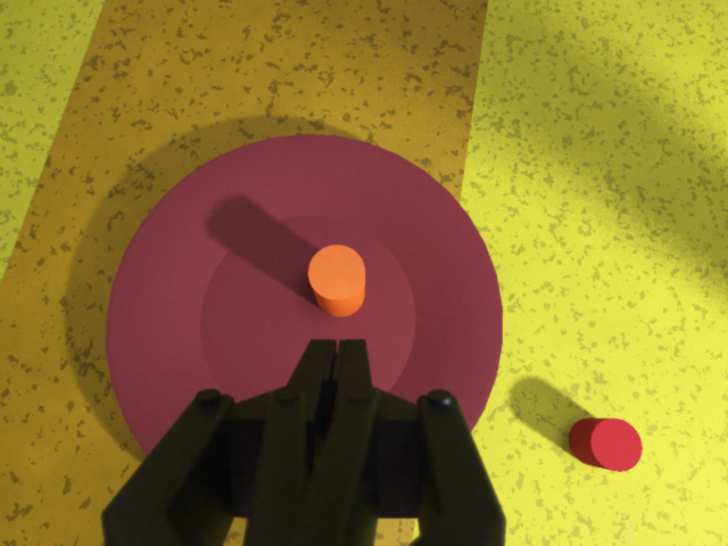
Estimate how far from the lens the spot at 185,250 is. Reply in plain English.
The depth is 12.3 in.
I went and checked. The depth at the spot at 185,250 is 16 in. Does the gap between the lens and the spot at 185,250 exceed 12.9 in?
Yep
